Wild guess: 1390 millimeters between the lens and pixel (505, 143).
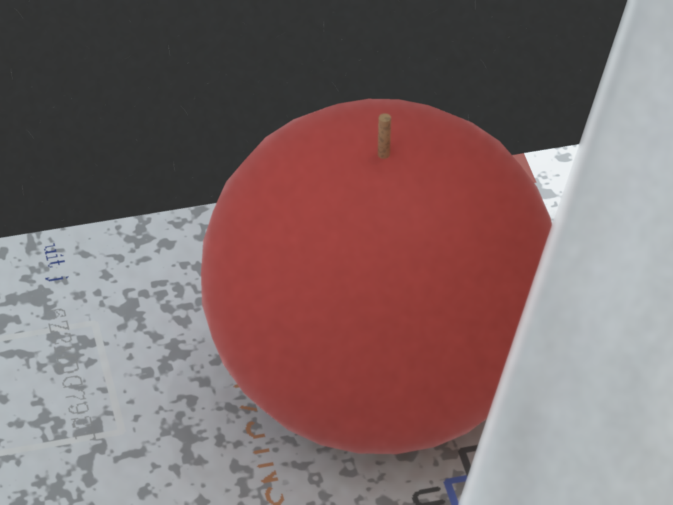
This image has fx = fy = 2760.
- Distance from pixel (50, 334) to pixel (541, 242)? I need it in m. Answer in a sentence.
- The 3D distance between pixel (541, 242) and pixel (50, 334) comes to 0.121 m.
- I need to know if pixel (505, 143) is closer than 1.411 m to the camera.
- yes
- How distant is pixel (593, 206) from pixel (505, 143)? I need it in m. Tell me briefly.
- Straight-line distance, pixel (505, 143) to pixel (593, 206): 0.872 m.
